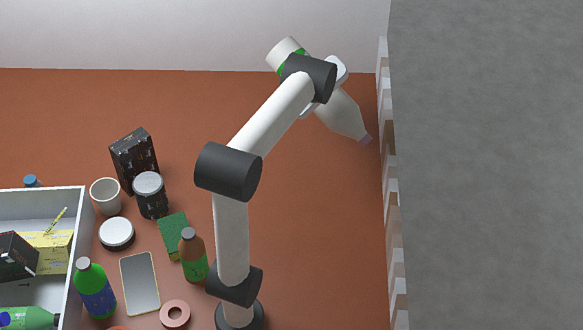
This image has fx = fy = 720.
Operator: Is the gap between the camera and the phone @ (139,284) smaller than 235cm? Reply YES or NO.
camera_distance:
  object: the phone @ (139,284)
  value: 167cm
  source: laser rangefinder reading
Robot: YES
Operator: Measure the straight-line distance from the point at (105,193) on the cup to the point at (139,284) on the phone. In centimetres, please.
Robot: approximately 27cm
